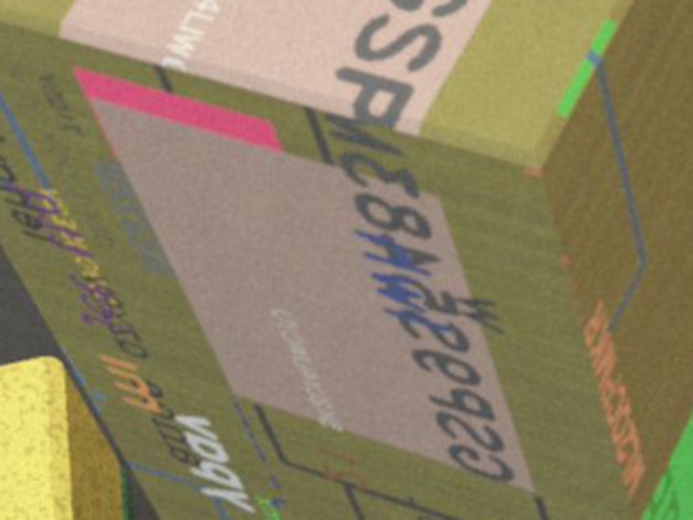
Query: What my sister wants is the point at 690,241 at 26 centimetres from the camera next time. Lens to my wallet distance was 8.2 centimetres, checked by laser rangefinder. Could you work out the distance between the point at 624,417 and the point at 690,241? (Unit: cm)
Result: 1.6 centimetres.
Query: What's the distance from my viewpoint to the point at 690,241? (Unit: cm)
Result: 20.9 centimetres.
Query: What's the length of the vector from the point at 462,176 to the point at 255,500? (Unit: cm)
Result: 8 centimetres.
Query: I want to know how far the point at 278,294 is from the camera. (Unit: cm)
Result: 21.2 centimetres.
